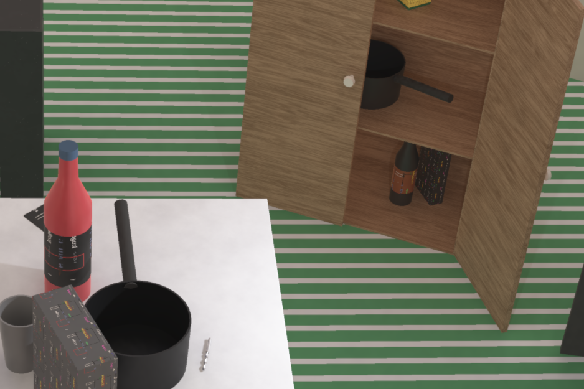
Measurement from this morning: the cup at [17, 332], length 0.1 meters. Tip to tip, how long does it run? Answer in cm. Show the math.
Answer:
True span ≈ 10.0 cm (your figure)
So the length is 10.0 cm.
